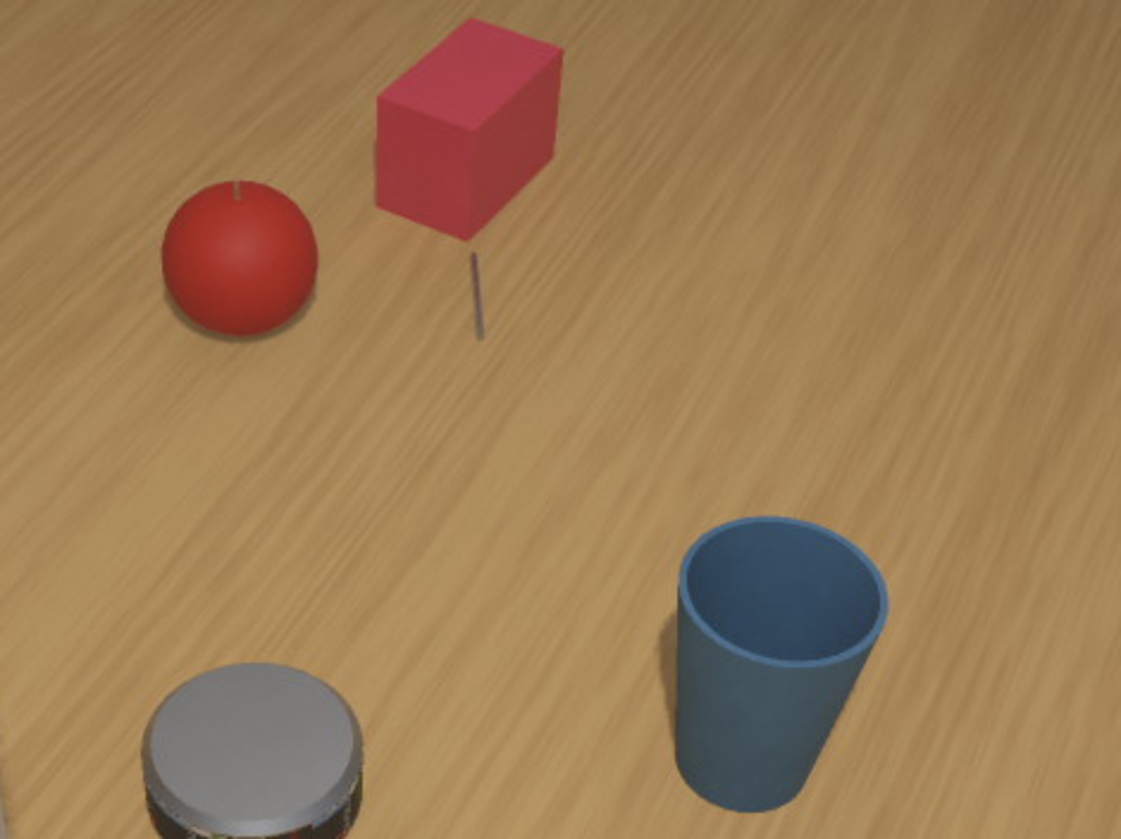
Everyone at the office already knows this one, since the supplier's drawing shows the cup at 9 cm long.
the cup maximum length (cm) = 9
